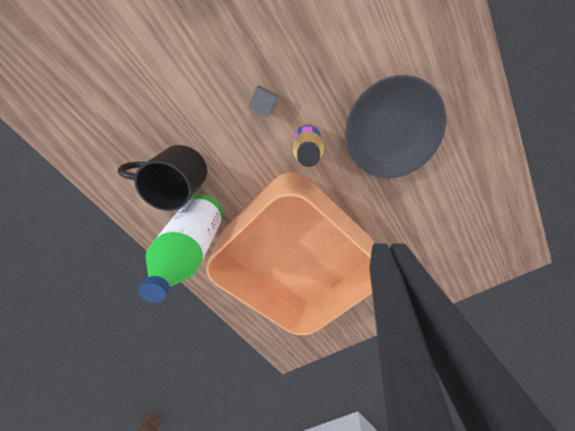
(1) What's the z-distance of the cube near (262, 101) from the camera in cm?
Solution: 40cm.
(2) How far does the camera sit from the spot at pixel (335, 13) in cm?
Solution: 38cm.
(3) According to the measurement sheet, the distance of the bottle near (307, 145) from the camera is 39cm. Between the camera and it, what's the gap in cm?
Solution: 39cm.
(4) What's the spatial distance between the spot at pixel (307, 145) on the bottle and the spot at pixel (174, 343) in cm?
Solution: 179cm.
